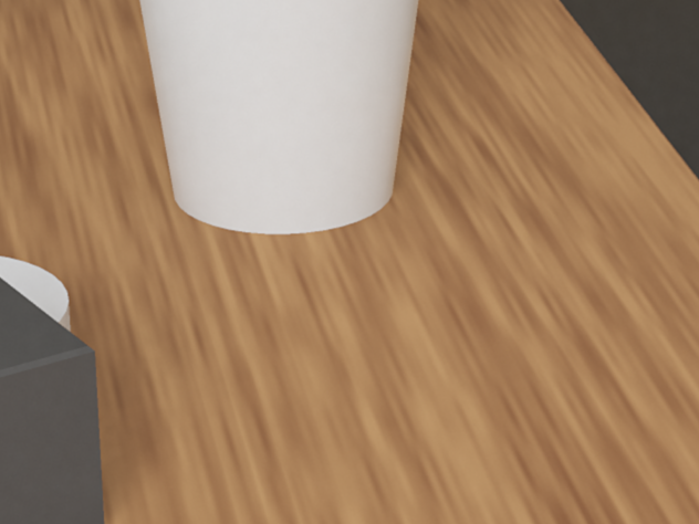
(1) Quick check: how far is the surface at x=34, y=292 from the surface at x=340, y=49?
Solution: 0.112 metres
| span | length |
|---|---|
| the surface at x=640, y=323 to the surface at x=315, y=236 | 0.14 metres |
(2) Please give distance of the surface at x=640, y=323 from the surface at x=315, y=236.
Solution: 0.14 metres
